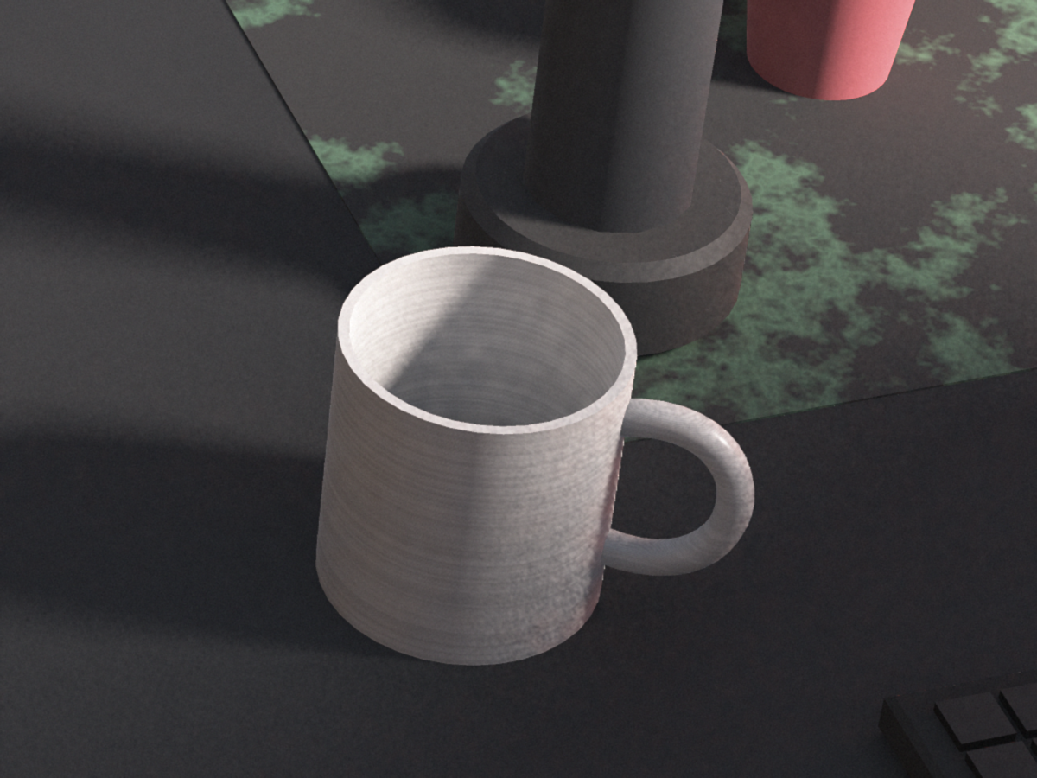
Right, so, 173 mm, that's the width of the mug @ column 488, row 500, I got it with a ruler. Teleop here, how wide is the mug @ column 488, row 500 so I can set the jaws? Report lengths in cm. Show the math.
Physical size ≈ 17.3 cm (from the question)
Answer: 17.3 cm
